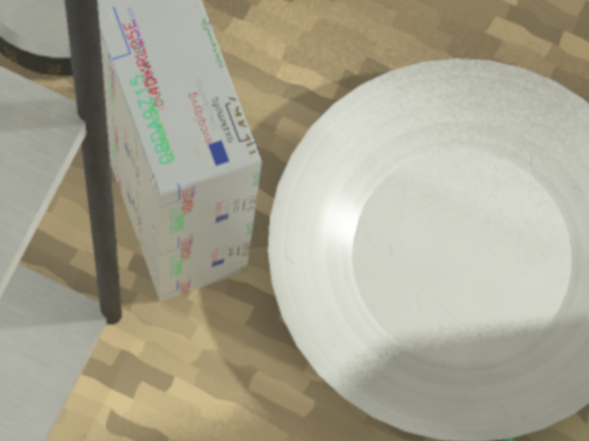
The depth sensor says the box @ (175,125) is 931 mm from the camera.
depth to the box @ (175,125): 931 mm
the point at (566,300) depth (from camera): 1102 mm
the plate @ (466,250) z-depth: 1106 mm
